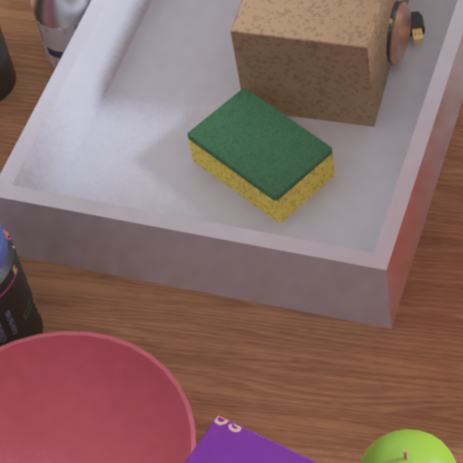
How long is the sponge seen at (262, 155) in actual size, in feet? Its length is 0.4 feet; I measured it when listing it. 0.4 feet
